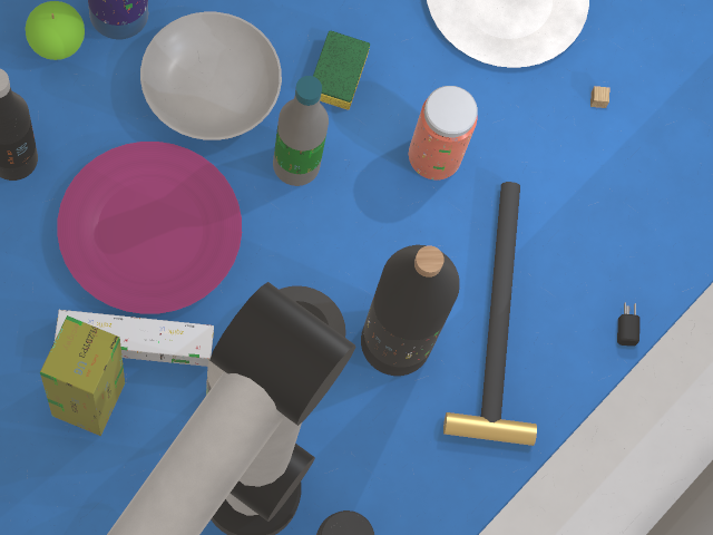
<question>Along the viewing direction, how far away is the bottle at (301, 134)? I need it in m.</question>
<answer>Roughly 2.07 meters.</answer>
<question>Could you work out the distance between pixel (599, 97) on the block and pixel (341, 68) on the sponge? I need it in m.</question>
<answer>Roughly 0.34 meters.</answer>
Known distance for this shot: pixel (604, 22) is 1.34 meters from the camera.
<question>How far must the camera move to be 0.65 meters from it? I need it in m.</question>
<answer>0.69 meters.</answer>
